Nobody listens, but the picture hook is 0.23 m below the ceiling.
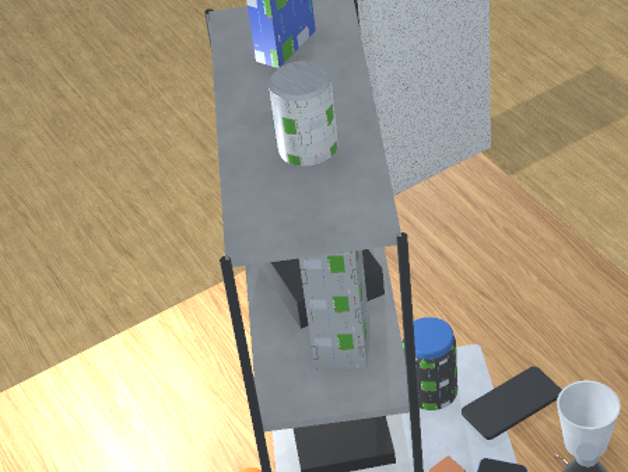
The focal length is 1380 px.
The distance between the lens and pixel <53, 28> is 4.26 m.
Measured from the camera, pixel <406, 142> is 3.46 m away.
